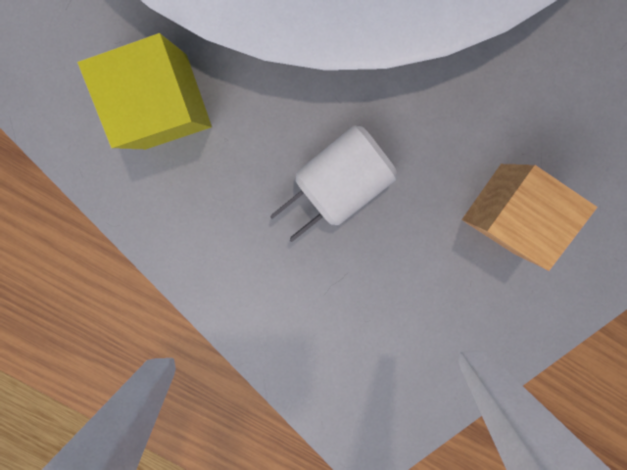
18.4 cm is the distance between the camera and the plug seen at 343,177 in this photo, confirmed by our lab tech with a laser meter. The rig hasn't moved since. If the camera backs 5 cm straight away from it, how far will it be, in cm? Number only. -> 23.4
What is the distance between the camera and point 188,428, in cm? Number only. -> 22.9
